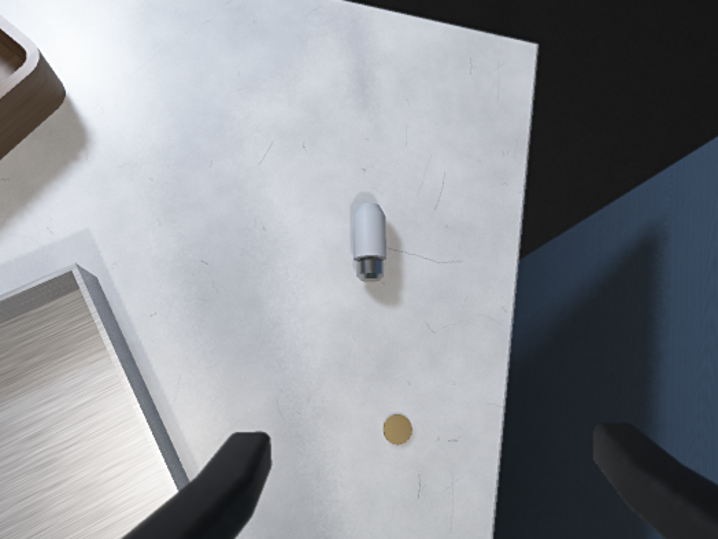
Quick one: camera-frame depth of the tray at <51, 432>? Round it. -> Around 0.38 m.
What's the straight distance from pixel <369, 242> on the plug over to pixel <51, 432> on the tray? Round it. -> Around 0.22 m.
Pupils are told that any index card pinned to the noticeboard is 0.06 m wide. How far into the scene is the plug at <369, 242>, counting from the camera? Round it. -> Around 0.4 m.
